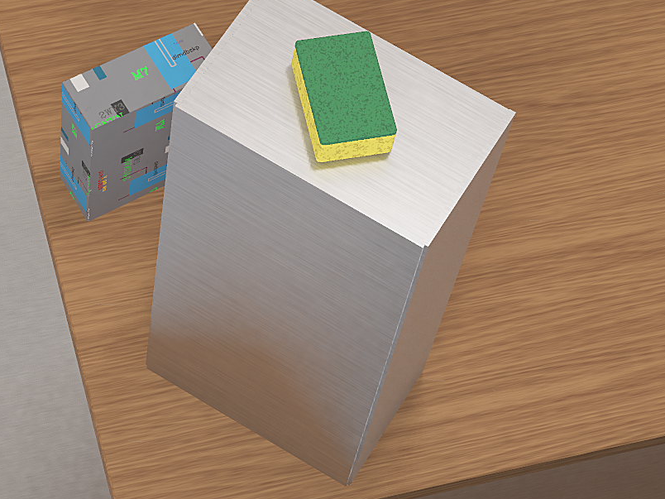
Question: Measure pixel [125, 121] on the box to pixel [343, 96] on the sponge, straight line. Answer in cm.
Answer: ~49 centimeters

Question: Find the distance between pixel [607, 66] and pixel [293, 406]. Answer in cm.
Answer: ~66 centimeters

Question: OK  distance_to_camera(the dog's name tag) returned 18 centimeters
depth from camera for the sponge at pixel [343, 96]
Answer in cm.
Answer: ~209 centimeters

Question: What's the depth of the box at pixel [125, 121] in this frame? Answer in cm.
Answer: ~253 centimeters

